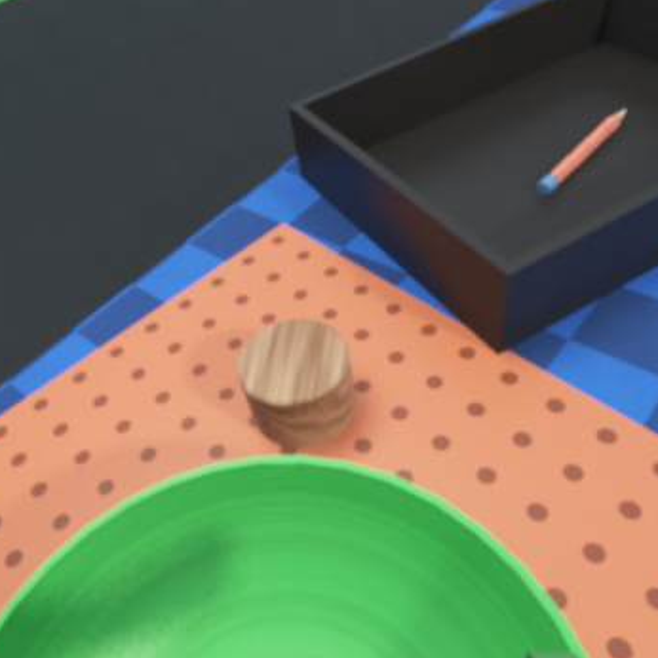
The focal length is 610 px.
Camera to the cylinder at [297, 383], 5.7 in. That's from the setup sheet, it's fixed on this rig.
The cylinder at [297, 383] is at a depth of 5.7 in.
